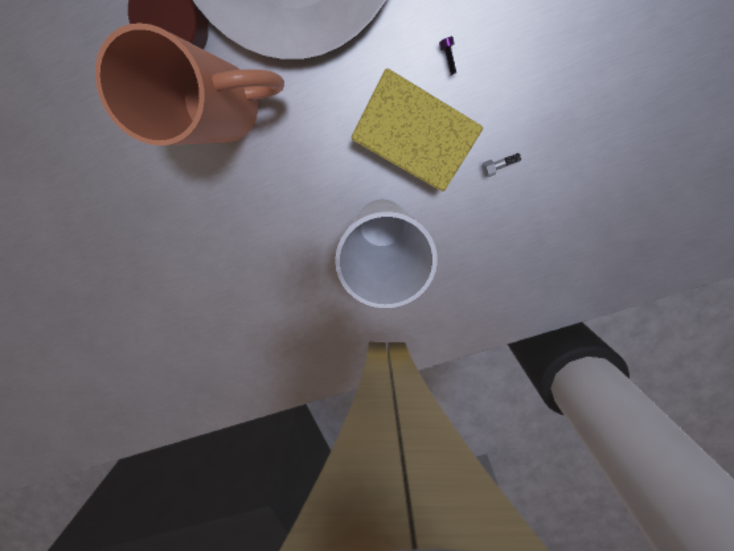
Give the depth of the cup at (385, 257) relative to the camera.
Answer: Approximately 0.329 meters
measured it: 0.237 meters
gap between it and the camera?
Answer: 0.237 meters
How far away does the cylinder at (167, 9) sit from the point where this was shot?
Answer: Approximately 0.193 meters
